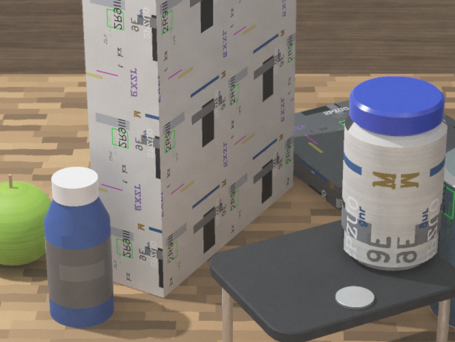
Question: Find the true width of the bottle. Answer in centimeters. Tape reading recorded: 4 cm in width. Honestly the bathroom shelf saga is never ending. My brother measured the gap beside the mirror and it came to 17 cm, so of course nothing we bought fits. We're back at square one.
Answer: 4

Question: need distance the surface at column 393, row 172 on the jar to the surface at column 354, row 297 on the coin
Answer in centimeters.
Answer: 7

